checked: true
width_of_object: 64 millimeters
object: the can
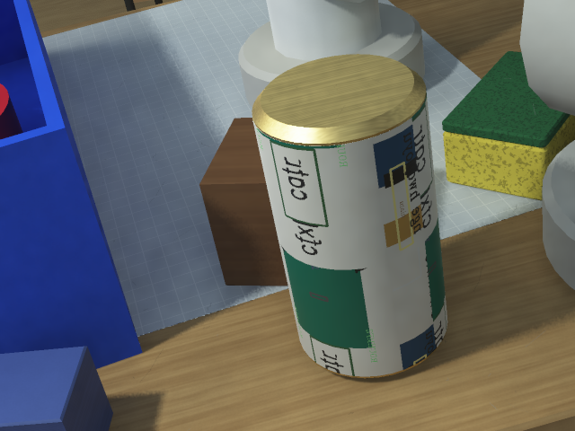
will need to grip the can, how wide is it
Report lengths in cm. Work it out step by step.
True size = 6.4 cm (given)
There's nothing to calculate: the width is 6.4 cm.
